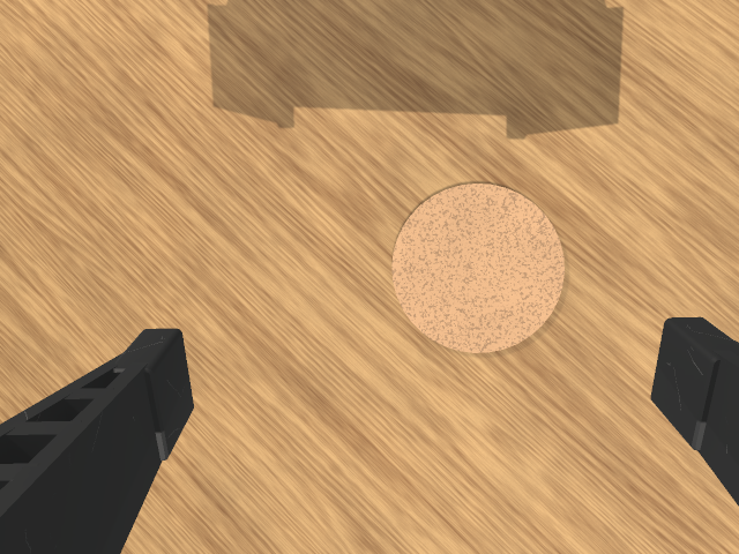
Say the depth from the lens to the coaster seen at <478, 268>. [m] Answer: 0.322
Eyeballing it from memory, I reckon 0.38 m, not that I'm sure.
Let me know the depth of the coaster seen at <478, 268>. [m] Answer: 0.322
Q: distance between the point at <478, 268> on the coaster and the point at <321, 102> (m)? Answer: 0.141
